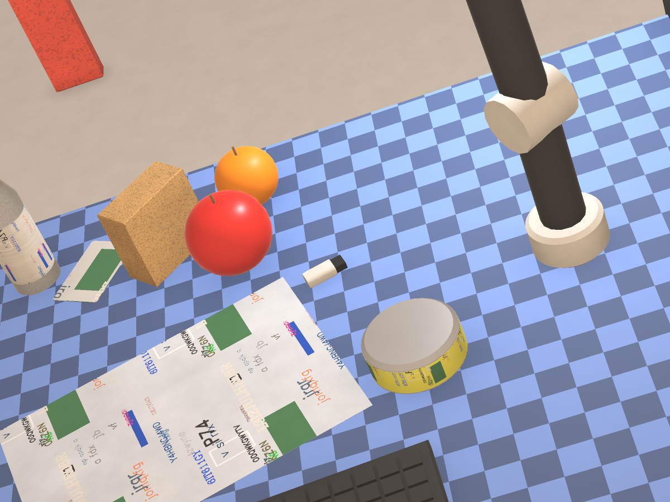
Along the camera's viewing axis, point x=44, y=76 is 12.3 feet out.
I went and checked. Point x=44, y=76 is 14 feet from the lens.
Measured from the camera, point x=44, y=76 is 14 feet away.
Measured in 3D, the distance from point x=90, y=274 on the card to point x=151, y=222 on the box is 0.4 feet.
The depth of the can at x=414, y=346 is 4.9 feet.
